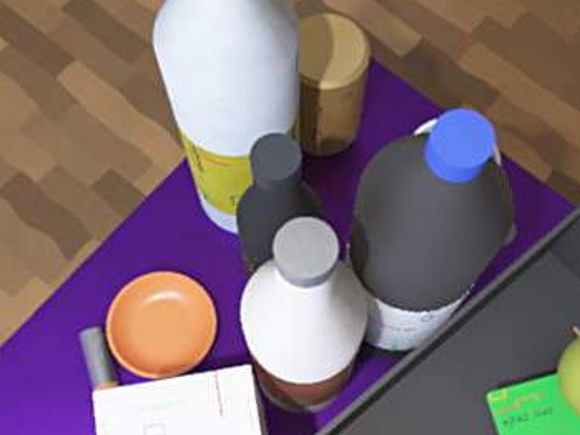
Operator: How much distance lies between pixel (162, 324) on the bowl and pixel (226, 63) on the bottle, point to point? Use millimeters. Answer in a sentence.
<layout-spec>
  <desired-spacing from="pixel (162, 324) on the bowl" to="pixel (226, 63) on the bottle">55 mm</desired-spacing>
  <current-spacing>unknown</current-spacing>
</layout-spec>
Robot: The Euclidean distance from pixel (162, 324) on the bowl to pixel (226, 63) on the bottle measures 275 mm.
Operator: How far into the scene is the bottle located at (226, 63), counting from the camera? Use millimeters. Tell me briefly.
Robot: The depth of the bottle located at (226, 63) is 462 mm.
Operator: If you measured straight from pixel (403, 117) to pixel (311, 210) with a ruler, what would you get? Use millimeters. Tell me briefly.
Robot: The Euclidean distance from pixel (403, 117) to pixel (311, 210) measures 237 mm.
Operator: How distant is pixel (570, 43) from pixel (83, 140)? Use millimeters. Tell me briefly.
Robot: The straight-line distance between pixel (83, 140) and pixel (570, 43) is 905 mm.
